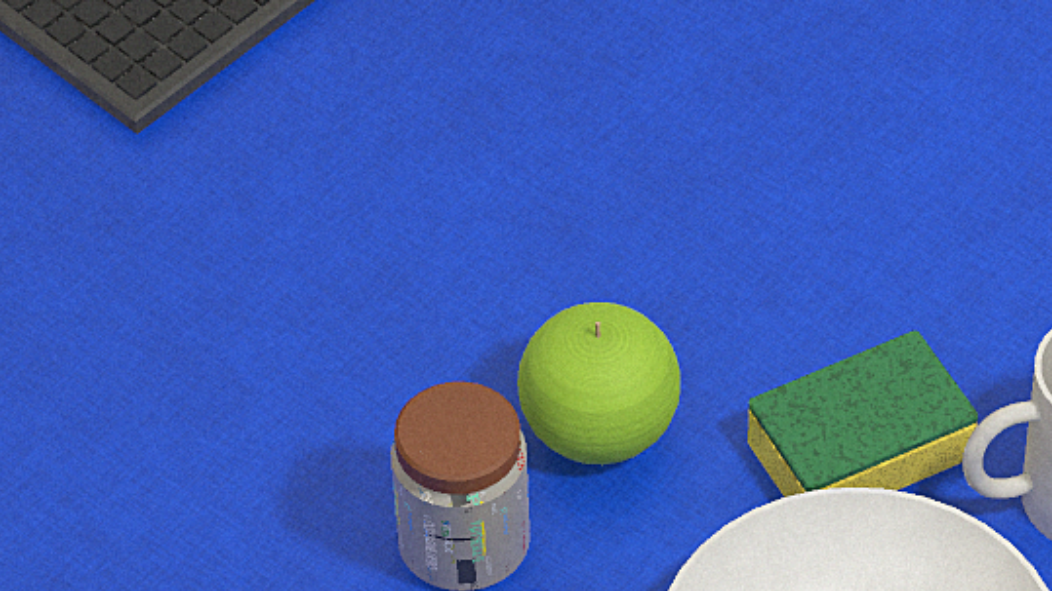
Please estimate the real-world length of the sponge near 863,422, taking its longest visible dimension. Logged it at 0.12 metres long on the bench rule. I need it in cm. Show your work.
True size ≈ 12.0 cm (your figure)
So the length is 12.0 cm.
